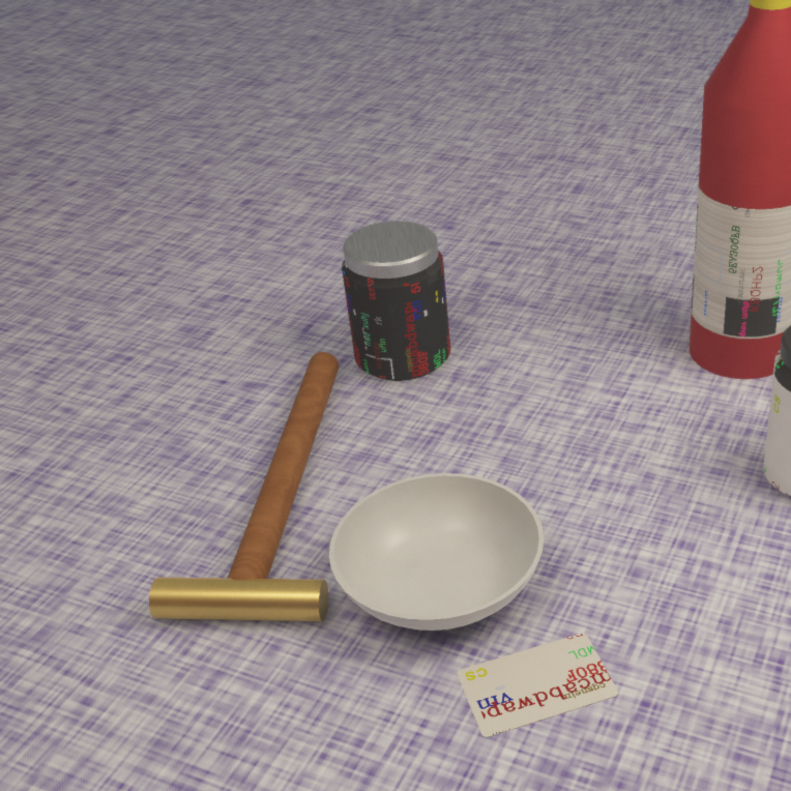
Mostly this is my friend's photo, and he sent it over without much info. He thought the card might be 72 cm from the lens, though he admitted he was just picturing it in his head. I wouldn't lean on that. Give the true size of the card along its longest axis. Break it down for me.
Depth ≈ 69.1 cm
Opposite edges: (470, 704), (601, 662)
Size in pixels = √((601 - 470)² + (704 - 662)²) = 138 px
Focal length ≈ 1140 px
True size = depth · size in pixels / focal length = 69.1 · 138 / 1140 = 8.4 cm
